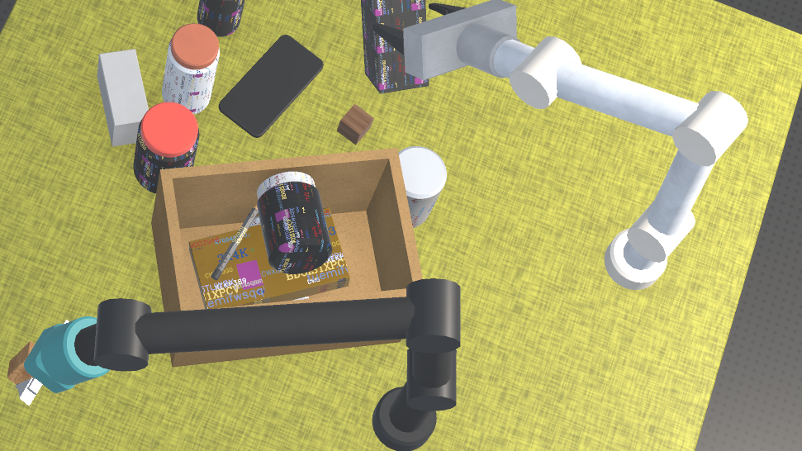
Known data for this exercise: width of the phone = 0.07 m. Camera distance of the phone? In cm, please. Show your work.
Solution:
Real size = 7.0 cm (as stated)
Edge pixels: (251, 68), (290, 103)
Size in pixels = sqrt((290 - 251)**2 + (103 - 68)**2) = 52 px
Focal length ~ 1880 px
Depth = focal length * real size / size in pixels = 1880 * 7.0 / 52 = 253.1 cm
